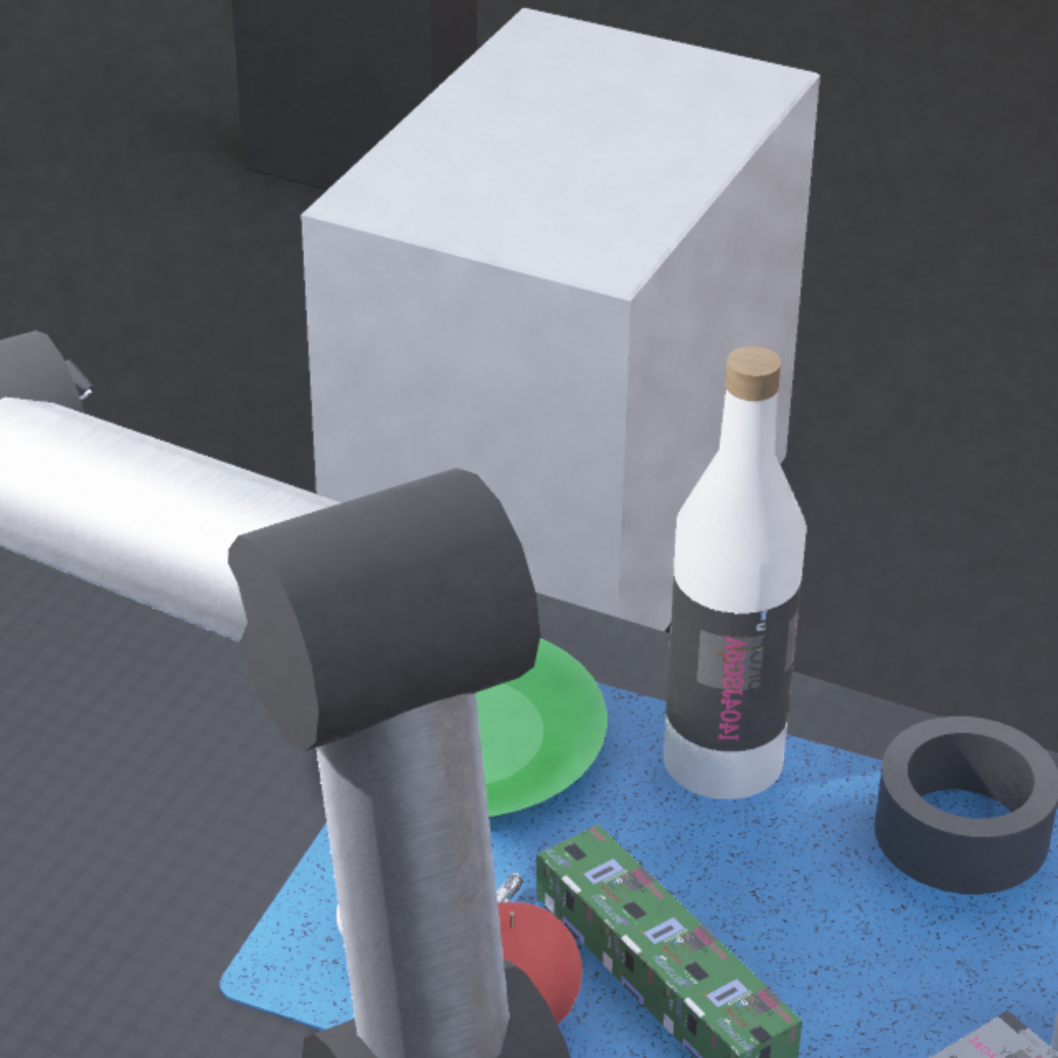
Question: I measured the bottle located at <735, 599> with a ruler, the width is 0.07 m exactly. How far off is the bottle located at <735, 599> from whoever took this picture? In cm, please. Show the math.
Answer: Actual size = 7.0 cm (from the question)
Opposite edges: (673, 568), (800, 576)
Apparent size = sqrt((800 - 673)**2 + (576 - 568)**2) = 127 px
Focal length ~ 2570 px
Distance = focal length * actual size / apparent size = 2570 * 7.0 / 127 = 141.7 cm
